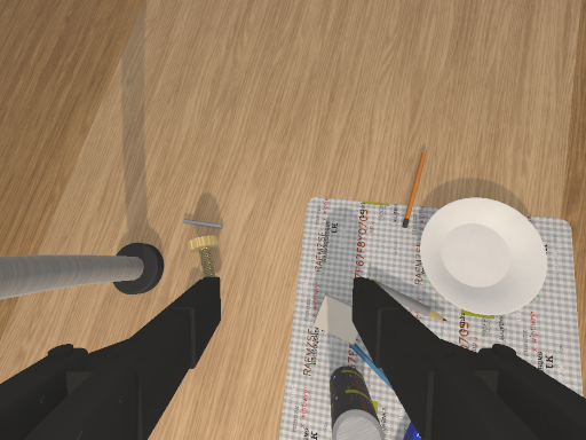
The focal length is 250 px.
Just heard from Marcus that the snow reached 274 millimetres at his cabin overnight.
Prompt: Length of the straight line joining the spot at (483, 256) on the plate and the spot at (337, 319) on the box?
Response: 249 millimetres.

